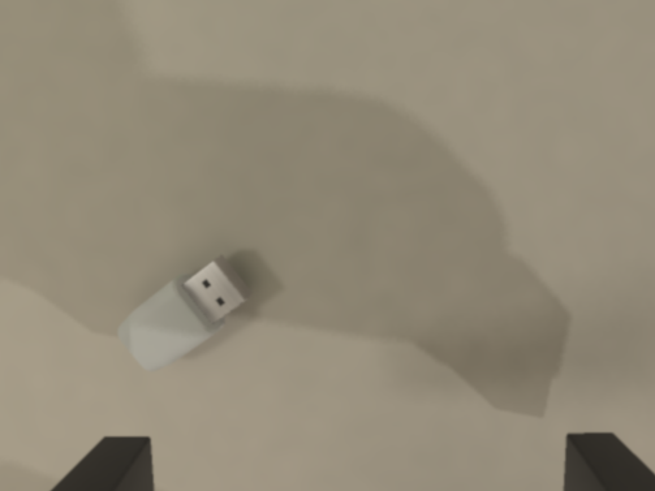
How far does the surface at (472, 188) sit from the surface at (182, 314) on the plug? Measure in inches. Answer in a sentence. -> Going straight from the surface at (182, 314) on the plug to the surface at (472, 188) covers 2.9 in.
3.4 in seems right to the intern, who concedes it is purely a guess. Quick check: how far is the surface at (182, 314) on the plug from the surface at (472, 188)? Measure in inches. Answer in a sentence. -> The Euclidean distance from the surface at (182, 314) on the plug to the surface at (472, 188) measures 2.9 in.
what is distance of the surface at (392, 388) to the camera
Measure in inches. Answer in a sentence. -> The camera sees the surface at (392, 388) at a depth of 6 in.
